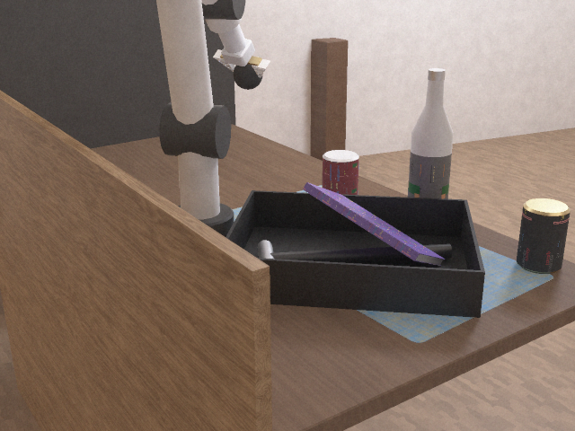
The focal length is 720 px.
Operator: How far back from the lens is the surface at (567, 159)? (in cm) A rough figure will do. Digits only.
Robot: 395
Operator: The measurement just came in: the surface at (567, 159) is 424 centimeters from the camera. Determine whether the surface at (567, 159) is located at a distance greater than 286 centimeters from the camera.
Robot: Yes
